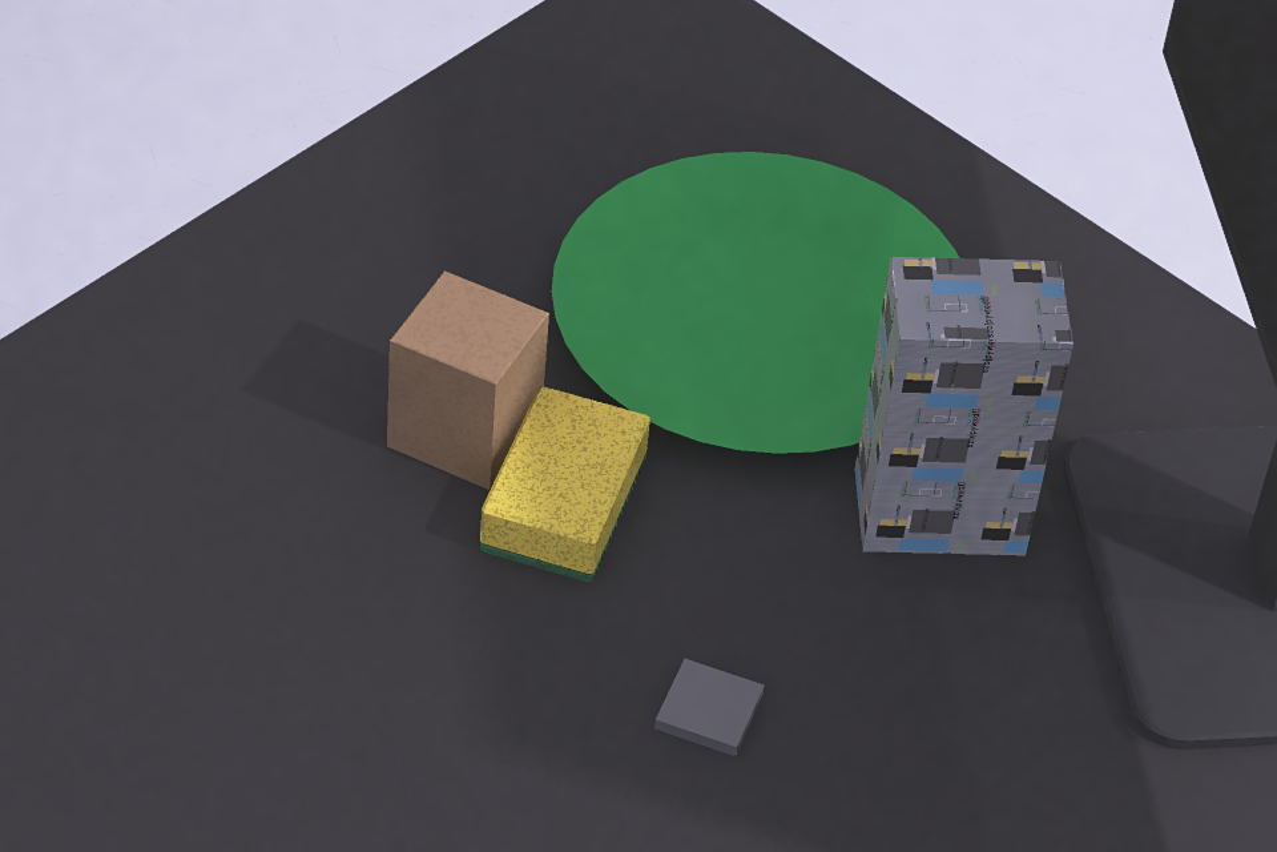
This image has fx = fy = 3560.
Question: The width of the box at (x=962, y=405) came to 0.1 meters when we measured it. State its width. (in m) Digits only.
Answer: 0.1

